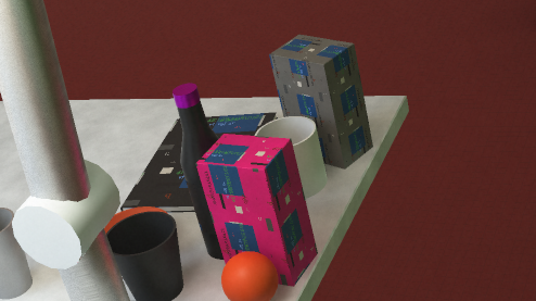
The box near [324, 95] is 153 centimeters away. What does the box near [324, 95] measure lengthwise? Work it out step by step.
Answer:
Depth: about 153.0 cm (your figure)
Endpoints: (309, 36), (333, 165)
Span in pixels = sqrt((333 - 309)^2 + (165 - 36)^2) = 131 px
Focal length: about 1000 px
Physical span = depth * span in pixels / focal length = 153.0 * 131 / 1000 = 20.0 cm
